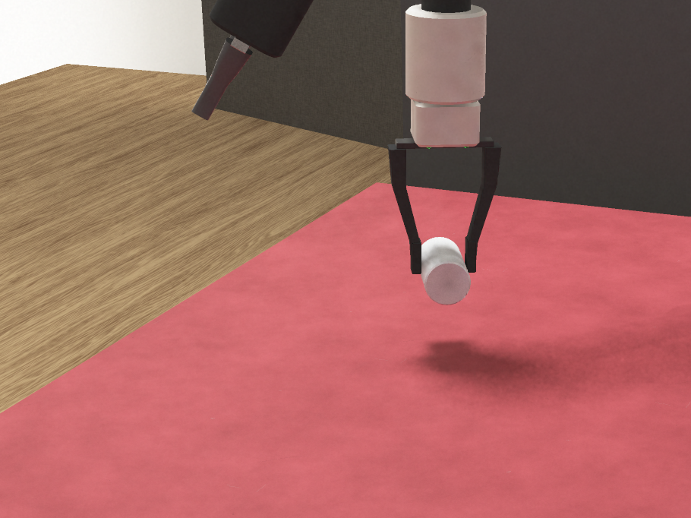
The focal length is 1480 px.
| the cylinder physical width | 0.04 m |
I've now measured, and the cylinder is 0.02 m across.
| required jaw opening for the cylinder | 0.02 m |
